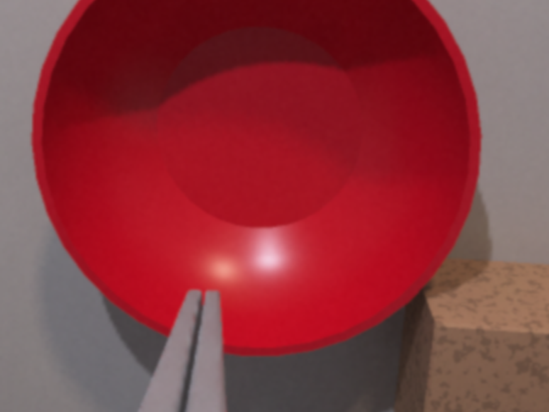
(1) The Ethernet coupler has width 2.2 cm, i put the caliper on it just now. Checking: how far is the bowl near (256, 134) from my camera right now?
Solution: 22.2 cm
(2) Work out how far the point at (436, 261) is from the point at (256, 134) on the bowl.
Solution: 6.9 cm
